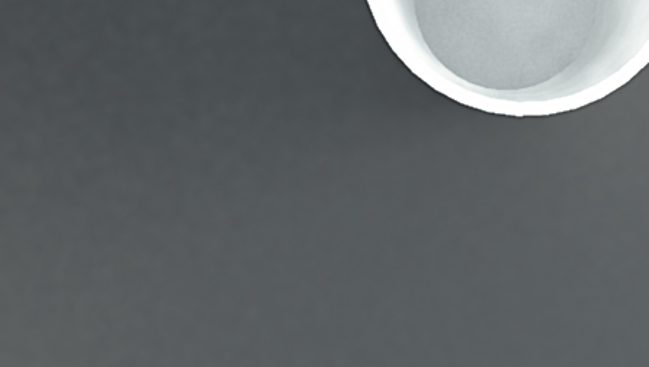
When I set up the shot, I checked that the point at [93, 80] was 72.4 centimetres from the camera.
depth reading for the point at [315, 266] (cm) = 72.1
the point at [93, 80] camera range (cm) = 72.4
